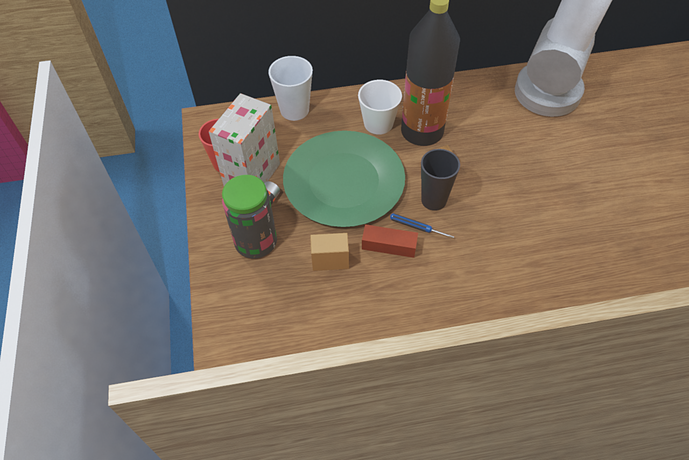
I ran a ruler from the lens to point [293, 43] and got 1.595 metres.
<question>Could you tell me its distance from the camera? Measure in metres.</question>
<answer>I'll go with the given 1.595 metres.</answer>
